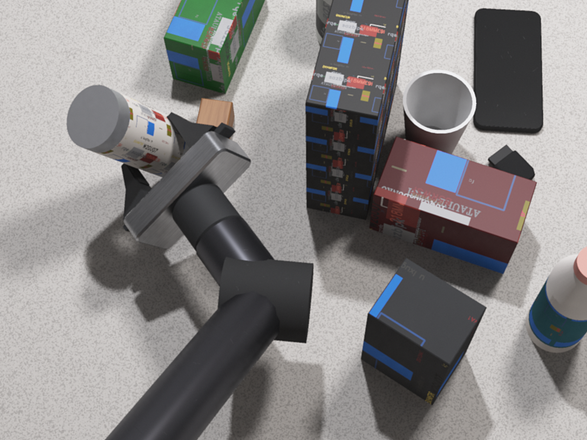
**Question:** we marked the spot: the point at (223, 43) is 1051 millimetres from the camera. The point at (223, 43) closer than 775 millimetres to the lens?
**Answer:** no

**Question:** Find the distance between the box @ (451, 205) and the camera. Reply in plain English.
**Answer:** 976 millimetres from the camera.

